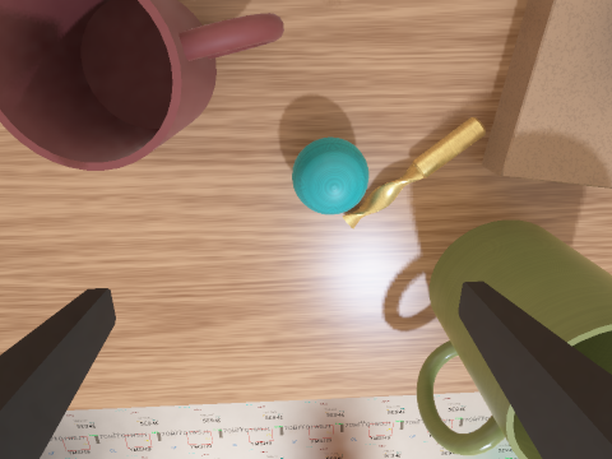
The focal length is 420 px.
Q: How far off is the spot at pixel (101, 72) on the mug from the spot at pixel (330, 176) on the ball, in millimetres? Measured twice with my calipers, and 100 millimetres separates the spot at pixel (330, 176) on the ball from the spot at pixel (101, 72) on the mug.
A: 100 millimetres
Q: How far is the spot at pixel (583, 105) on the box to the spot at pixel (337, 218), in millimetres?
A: approximately 108 millimetres
